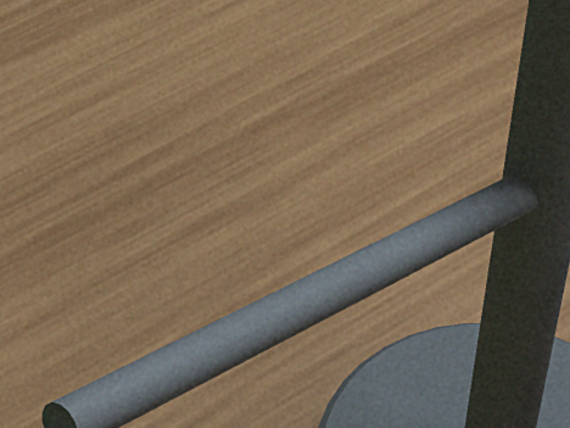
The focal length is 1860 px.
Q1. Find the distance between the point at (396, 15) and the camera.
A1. 33.9 in from the camera.

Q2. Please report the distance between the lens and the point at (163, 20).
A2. About 33.7 in.

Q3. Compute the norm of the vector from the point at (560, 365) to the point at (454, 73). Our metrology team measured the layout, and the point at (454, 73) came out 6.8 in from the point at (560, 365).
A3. It comes to 6.8 in.

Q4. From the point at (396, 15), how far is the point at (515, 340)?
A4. 11.2 in

